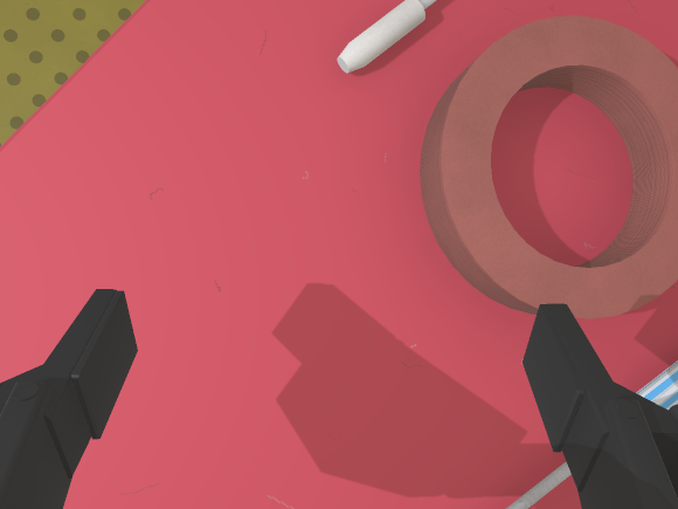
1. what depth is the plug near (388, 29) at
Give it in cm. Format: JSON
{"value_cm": 21.6}
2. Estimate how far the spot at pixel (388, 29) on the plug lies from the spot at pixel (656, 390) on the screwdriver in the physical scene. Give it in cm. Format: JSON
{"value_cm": 17.7}
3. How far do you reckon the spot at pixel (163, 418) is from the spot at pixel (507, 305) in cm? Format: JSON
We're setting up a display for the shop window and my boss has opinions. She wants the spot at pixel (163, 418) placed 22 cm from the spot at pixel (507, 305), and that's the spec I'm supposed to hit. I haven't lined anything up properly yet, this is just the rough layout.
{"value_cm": 13.7}
